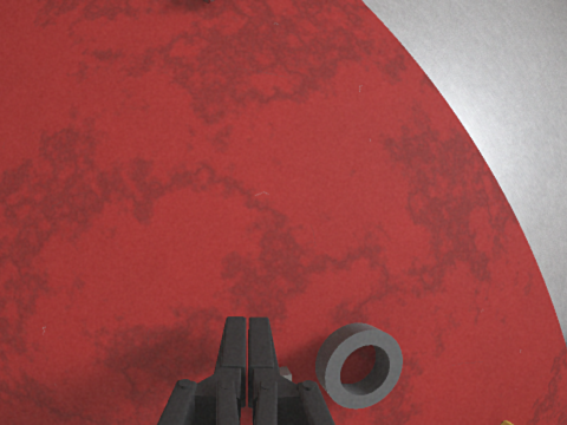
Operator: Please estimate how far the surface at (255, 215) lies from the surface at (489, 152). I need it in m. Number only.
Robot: 1.534
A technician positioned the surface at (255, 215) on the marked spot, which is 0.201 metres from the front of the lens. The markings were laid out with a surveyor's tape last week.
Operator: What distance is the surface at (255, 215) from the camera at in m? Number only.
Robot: 0.201
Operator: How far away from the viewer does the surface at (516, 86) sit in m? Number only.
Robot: 1.523
